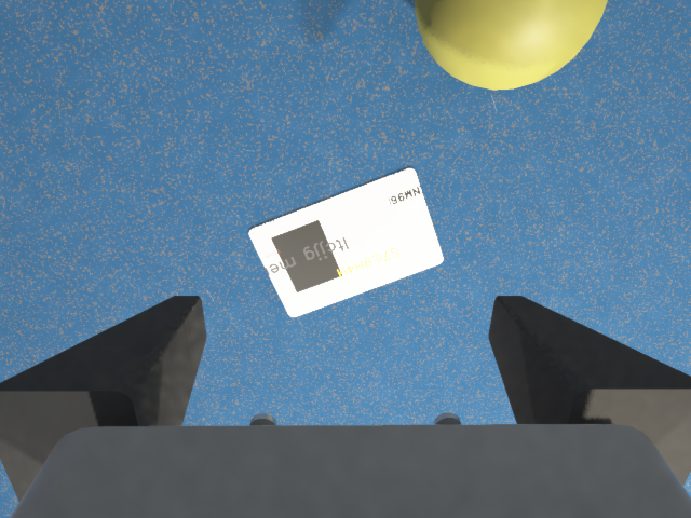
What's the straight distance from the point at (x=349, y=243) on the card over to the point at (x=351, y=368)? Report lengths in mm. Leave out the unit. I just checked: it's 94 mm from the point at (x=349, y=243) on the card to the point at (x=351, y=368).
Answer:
94
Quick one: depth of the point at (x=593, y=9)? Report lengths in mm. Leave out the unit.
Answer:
197
